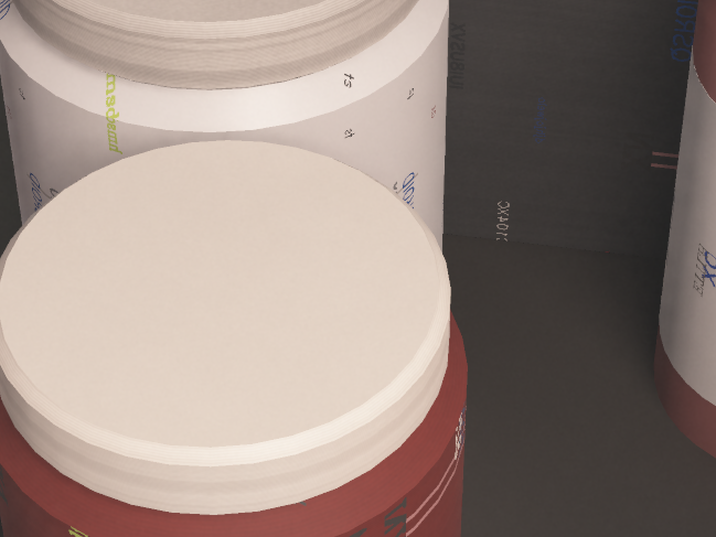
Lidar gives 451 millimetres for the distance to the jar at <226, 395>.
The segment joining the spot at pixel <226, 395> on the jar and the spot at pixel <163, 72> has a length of 98 millimetres.
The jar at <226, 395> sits 451 millimetres from the camera.
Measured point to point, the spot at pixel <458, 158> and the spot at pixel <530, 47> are 49 millimetres apart.
